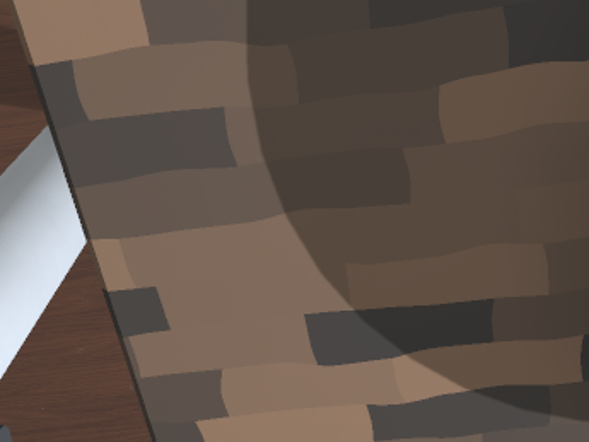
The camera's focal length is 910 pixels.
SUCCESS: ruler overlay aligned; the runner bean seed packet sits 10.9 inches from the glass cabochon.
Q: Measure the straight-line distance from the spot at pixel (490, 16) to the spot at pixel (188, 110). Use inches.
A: 2.4 inches.
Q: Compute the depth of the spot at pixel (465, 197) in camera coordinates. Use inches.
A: 7.2 inches.
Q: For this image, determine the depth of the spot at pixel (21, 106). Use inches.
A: 44.7 inches.
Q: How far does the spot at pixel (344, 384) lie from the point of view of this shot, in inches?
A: 8.2 inches.
